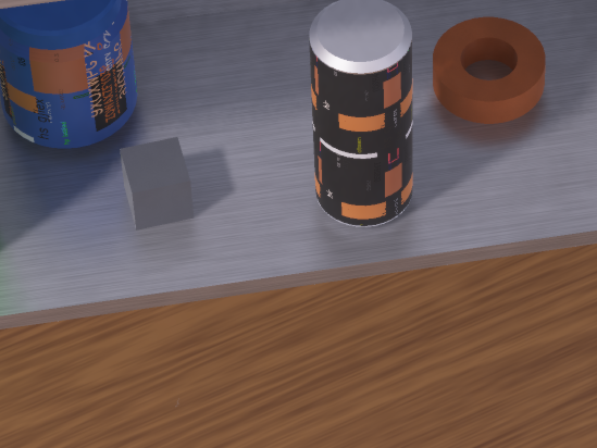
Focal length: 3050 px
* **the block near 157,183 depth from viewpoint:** 5.4 ft.
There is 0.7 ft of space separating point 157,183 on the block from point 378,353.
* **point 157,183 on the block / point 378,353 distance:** 0.7 ft.
